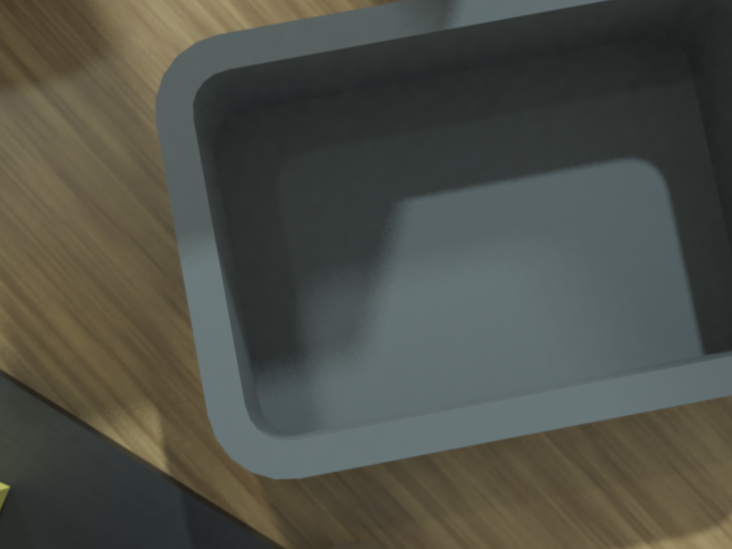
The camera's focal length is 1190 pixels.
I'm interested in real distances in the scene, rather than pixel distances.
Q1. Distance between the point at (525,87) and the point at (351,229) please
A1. 1.9 inches.

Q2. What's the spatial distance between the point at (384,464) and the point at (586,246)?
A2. 2.5 inches.

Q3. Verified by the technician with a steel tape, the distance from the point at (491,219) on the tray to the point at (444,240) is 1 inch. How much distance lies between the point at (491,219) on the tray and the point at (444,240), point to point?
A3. 1 inch.

